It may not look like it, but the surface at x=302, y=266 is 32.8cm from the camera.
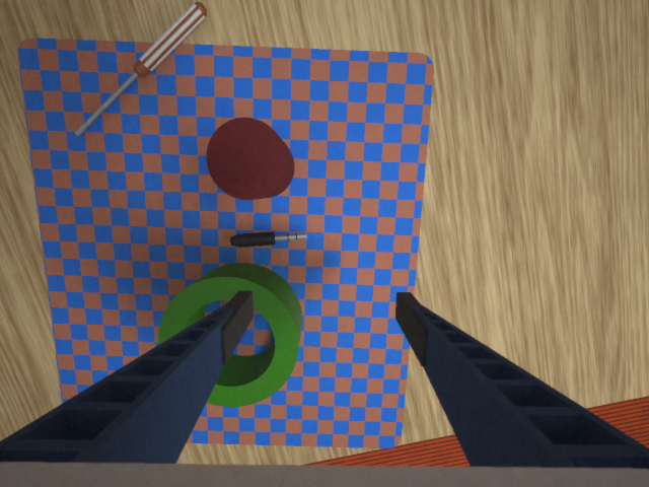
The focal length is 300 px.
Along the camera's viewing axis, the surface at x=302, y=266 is 32.8cm out.
